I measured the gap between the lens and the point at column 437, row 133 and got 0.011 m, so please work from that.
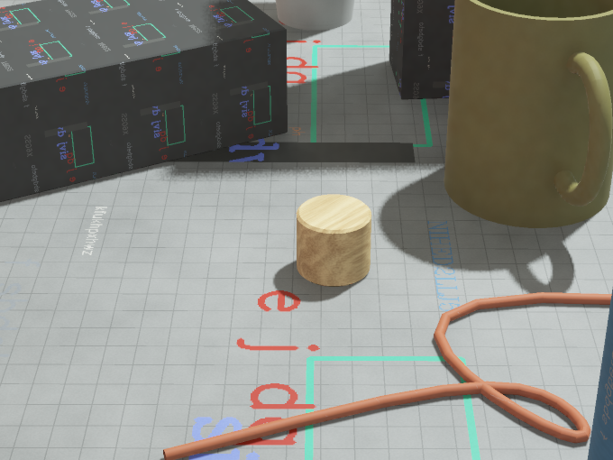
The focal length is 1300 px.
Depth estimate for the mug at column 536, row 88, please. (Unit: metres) About 0.591 m from the camera.
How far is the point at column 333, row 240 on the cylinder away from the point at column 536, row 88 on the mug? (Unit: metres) Roughly 0.117 m.
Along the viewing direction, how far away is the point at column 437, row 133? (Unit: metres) That 0.011 m doesn't fit this picture. I'd estimate 0.714 m.
